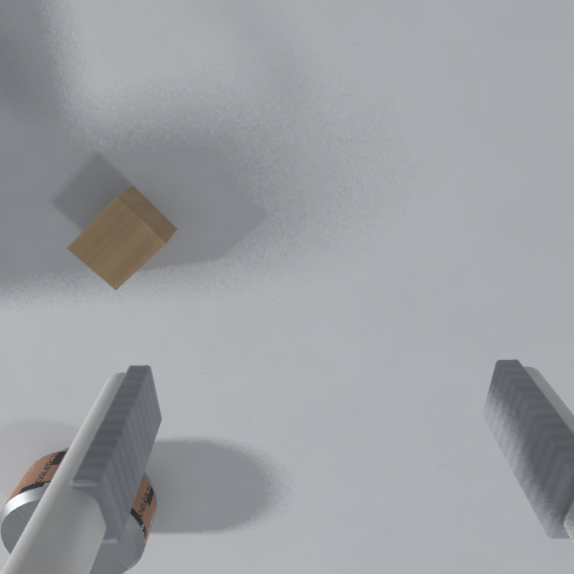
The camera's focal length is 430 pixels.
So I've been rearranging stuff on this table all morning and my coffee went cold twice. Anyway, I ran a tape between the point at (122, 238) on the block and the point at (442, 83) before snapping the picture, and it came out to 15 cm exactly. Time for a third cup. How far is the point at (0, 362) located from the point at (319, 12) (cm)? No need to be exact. 24
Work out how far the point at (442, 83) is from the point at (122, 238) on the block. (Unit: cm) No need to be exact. 15
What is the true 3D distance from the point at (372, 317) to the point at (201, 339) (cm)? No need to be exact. 9
